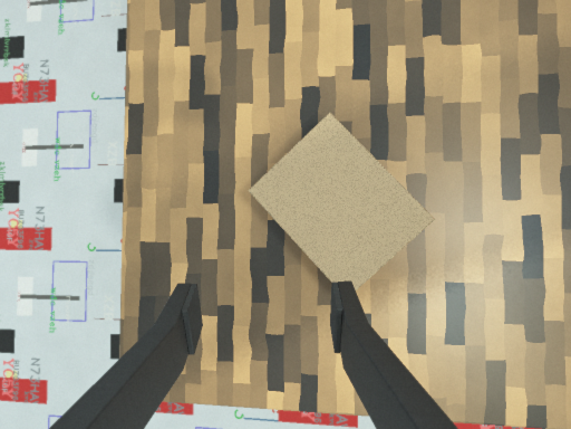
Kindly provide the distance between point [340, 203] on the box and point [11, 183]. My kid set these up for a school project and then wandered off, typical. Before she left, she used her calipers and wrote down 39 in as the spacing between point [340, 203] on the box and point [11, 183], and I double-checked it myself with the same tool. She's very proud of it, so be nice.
39 in
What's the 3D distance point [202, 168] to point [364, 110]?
About 5 in
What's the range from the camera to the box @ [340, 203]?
About 9.5 in
